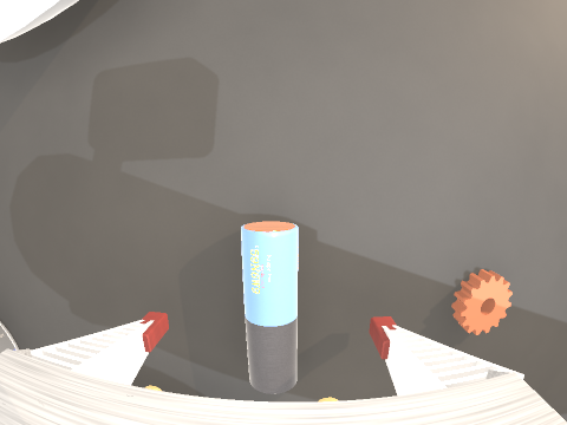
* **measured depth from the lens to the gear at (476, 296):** 0.117 meters
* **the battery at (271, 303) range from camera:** 0.107 meters
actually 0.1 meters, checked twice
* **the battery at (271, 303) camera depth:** 0.1 meters
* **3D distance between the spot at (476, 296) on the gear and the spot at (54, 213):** 0.19 meters
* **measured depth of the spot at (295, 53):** 0.106 meters
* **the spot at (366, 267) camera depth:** 0.118 meters
